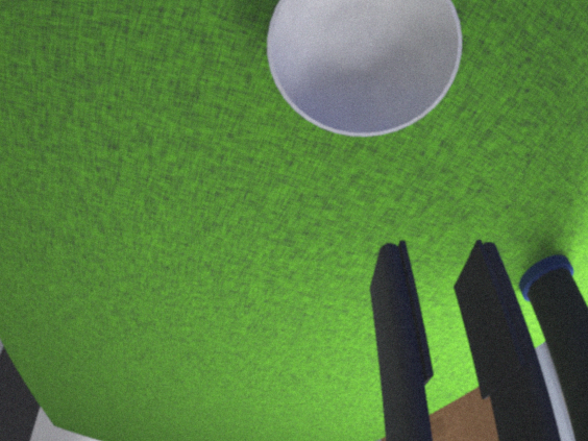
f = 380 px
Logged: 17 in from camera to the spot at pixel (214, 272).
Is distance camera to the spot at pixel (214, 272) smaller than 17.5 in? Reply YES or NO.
YES
